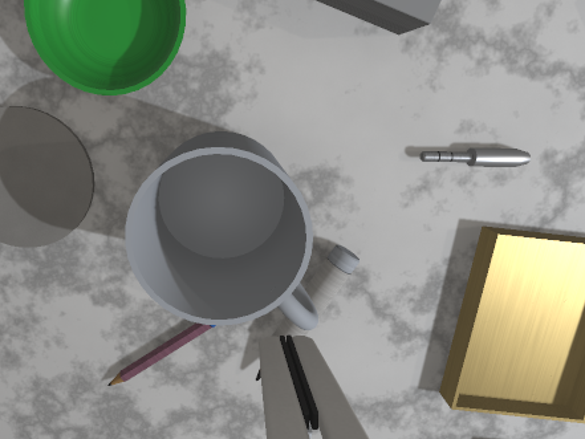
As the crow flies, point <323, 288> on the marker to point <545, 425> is 20.5 centimetres.
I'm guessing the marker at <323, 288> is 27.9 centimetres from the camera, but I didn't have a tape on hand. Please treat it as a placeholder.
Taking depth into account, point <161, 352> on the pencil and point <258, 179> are 13.5 centimetres apart.
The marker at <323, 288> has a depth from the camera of 26.5 centimetres.
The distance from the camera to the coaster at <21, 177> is 22.6 centimetres.
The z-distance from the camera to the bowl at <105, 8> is 20.6 centimetres.
